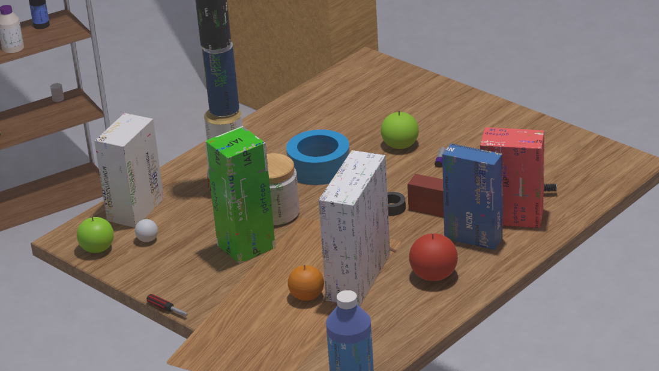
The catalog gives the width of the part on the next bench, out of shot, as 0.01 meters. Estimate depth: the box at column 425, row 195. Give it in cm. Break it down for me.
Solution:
Physical size ≈ 6.4 cm
Opposite edges: (408, 195), (443, 195)
Size in pixels = 443 - 408 = 35 px
Focal length ≈ 1710 px
Distance from the camera = focal length * physical size / size in pixels = 1710 * 6.4 / 35 = 312.7 cm
